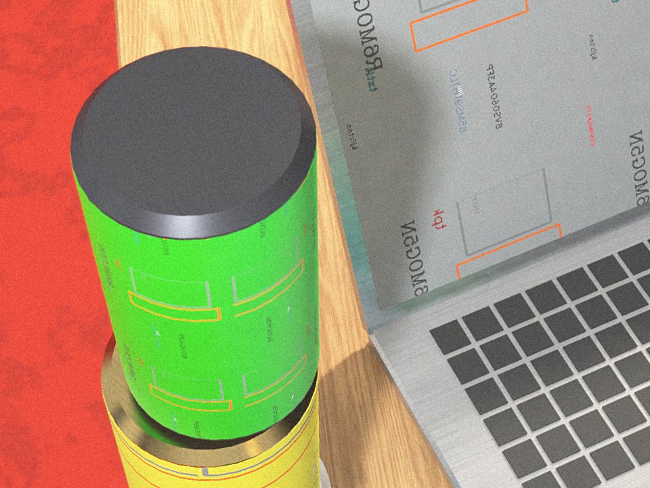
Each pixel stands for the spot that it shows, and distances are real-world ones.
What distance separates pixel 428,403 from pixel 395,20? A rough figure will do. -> 19 cm
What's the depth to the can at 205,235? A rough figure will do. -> 35 cm
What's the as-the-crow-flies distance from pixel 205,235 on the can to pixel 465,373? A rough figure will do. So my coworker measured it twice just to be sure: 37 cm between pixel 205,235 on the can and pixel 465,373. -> 37 cm
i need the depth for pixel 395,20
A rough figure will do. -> 65 cm
